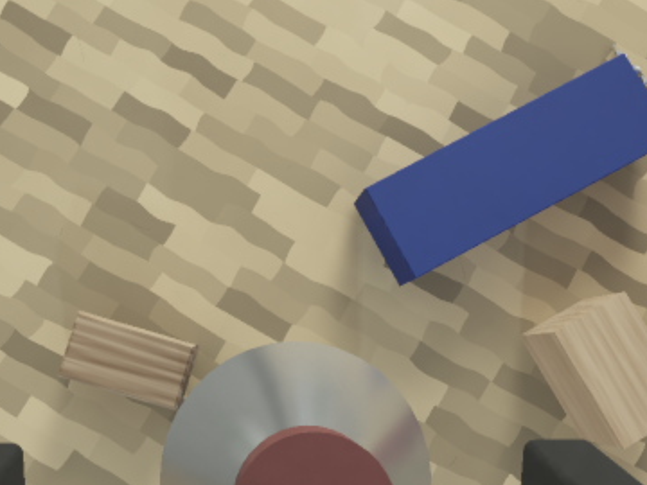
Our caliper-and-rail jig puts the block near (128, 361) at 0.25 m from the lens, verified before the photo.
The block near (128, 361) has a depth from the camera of 0.25 m.
